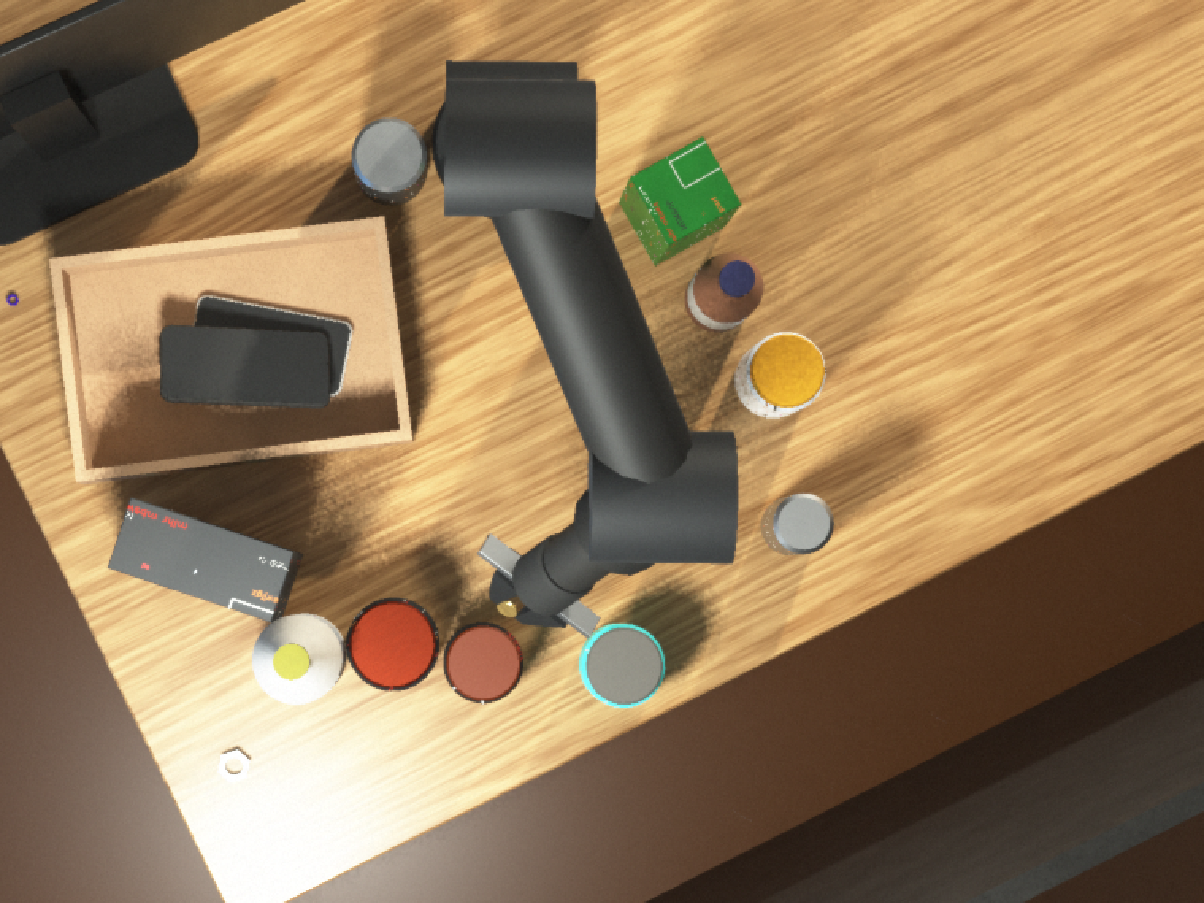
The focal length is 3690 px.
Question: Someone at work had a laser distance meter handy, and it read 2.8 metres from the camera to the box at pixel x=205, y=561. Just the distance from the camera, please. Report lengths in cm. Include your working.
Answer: Depth = 280.0 cm (from the question)
There's nothing to calculate: the depth is 280.0 cm.
